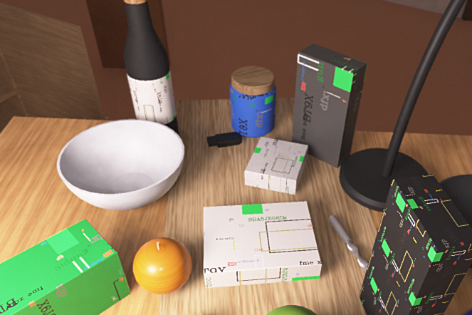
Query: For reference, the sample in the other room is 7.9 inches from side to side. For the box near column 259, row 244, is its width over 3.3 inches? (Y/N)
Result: Y
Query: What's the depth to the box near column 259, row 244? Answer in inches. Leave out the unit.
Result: 20.9
